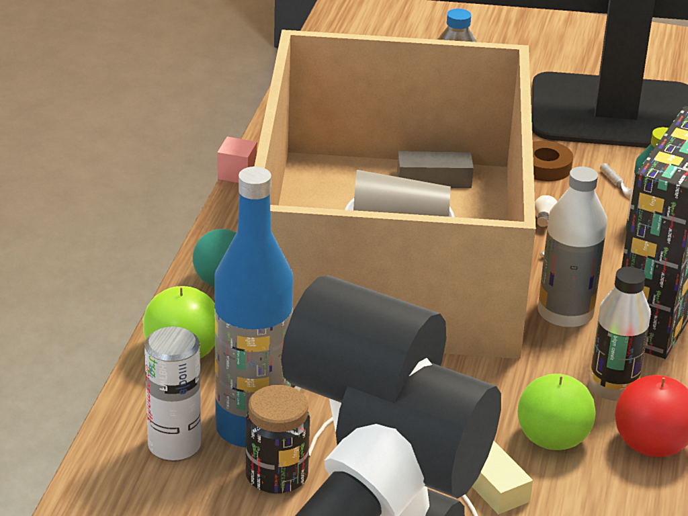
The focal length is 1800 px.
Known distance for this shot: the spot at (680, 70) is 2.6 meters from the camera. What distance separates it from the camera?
2.6 meters
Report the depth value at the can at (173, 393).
1.81 meters
